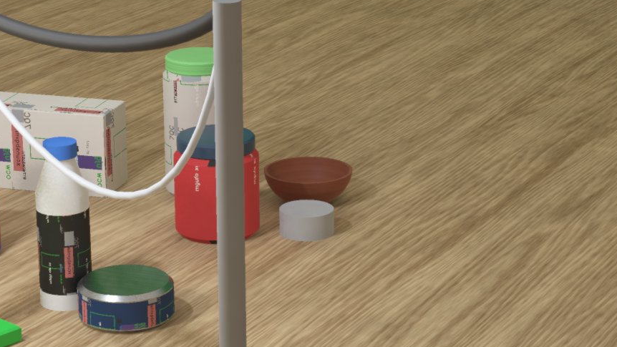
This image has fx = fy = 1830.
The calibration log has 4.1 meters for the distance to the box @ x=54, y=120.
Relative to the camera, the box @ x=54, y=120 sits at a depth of 4.1 meters.
